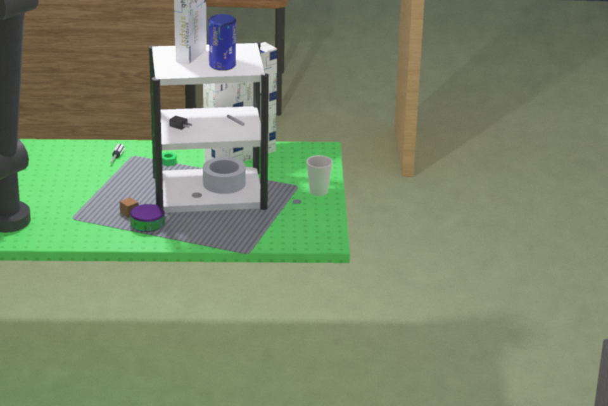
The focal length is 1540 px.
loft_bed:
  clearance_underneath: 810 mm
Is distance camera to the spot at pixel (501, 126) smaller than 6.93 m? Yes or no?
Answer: yes
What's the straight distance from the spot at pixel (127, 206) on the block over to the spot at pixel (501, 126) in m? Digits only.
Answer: 2.3
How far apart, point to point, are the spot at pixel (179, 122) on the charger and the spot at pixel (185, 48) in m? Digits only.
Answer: 0.19
